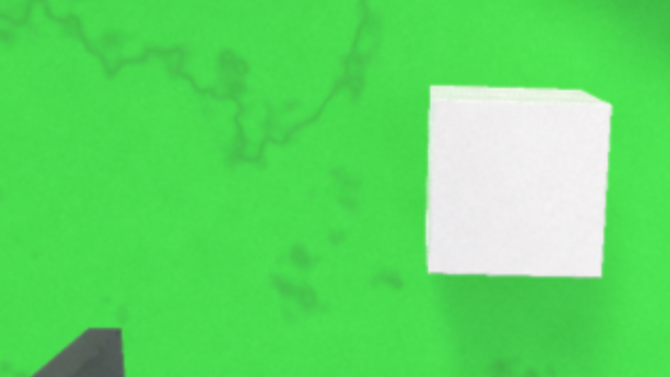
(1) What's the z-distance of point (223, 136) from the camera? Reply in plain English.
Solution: About 21.4 cm.
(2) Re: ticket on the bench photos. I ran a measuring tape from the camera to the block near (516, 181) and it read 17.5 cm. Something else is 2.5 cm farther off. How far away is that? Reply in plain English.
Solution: Going by the figure you gave, it's 20 cm.
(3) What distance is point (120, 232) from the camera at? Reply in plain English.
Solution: 22 cm from the camera.
